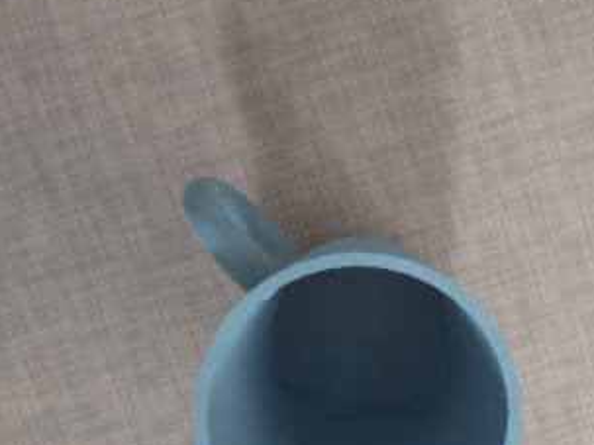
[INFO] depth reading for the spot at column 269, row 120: 24.3cm
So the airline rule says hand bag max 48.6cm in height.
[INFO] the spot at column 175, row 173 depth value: 24.7cm
